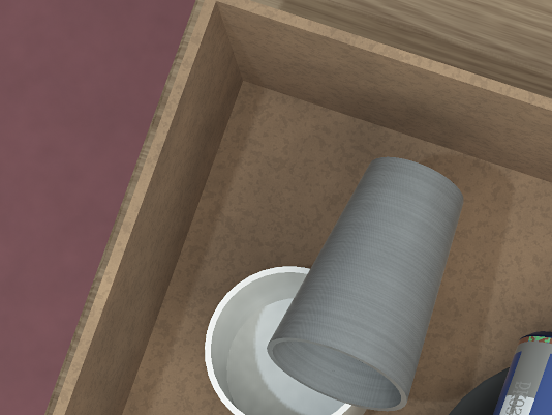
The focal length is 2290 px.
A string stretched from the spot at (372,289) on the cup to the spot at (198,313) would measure 19 cm.
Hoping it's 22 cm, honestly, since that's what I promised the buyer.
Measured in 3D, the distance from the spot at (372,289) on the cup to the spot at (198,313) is 19 cm.
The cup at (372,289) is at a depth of 110 cm.
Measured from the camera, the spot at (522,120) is 115 cm away.
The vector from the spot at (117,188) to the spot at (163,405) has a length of 91 cm.
